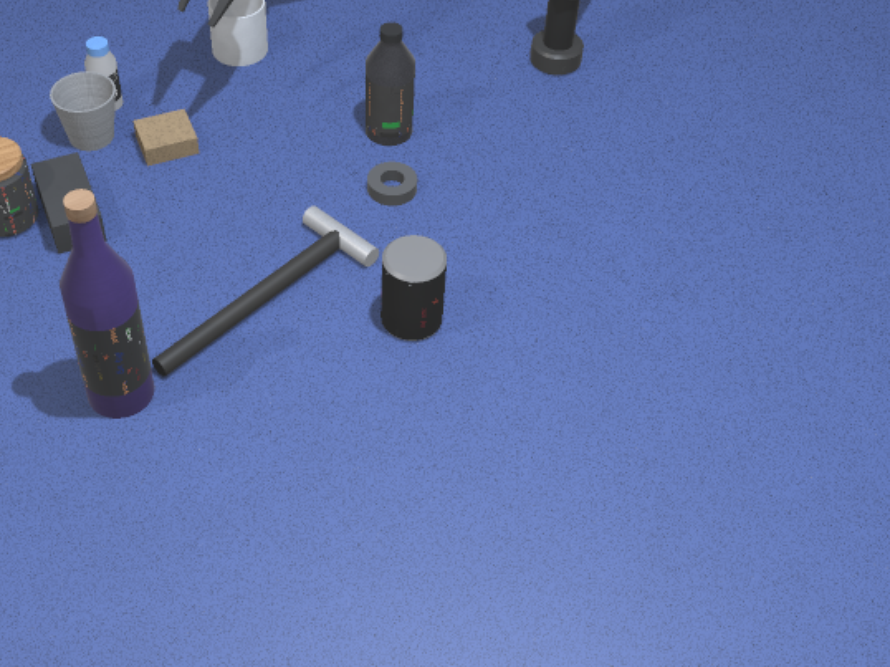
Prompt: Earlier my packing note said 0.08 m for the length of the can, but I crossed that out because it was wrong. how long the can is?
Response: about 0.12 m

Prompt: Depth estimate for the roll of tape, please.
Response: about 1.63 m

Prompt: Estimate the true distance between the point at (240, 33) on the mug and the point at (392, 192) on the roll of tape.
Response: about 0.36 m

